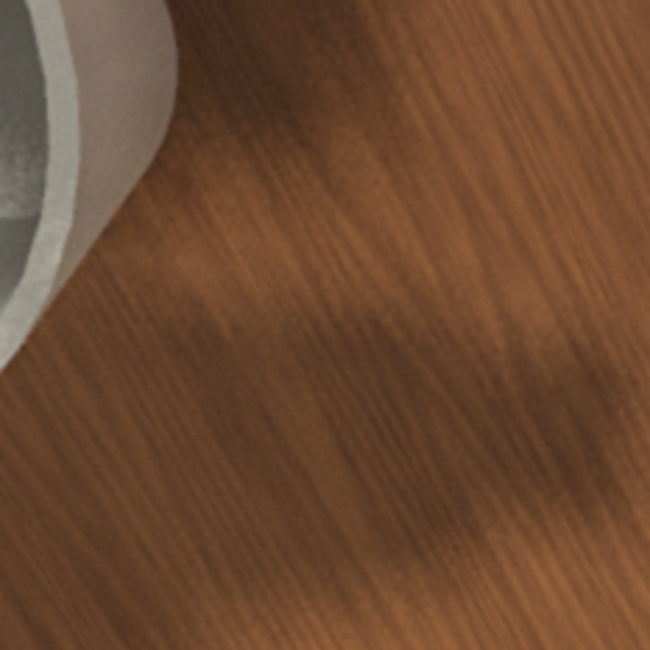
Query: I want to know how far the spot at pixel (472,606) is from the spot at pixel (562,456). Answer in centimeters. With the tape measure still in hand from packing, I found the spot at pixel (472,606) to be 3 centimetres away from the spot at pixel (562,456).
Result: 3 centimetres
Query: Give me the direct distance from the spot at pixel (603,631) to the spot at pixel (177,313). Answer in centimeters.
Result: 9 centimetres
